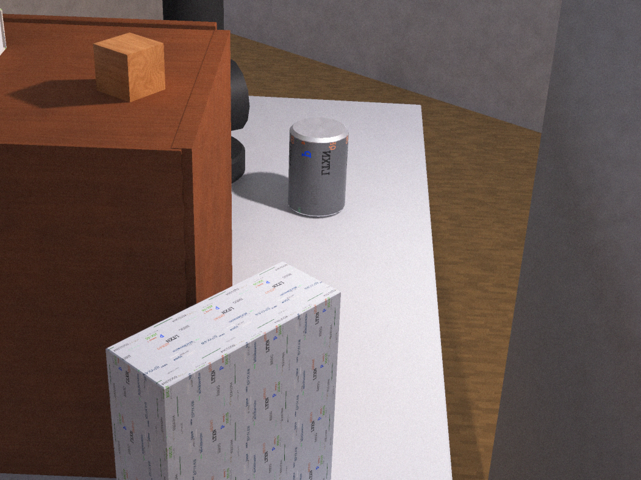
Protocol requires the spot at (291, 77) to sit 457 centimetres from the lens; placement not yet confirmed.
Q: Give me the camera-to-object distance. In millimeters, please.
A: 4291 millimetres
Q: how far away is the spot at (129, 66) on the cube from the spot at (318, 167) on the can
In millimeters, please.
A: 497 millimetres
